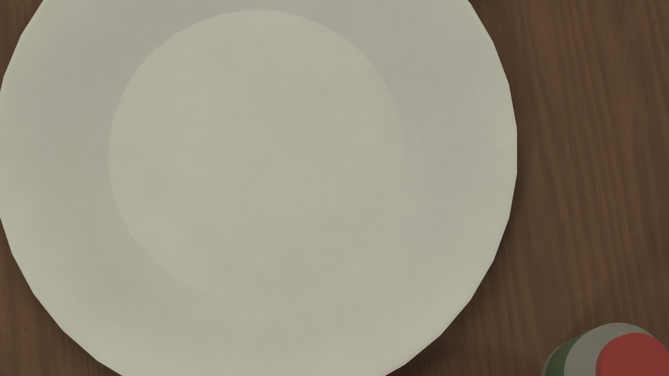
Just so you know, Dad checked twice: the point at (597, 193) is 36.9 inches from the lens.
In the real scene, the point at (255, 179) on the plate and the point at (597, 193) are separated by 7.1 inches, point to point.
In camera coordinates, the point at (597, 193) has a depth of 36.9 inches.
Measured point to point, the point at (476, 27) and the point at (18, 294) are 10.9 inches apart.
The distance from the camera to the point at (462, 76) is 36.5 inches.
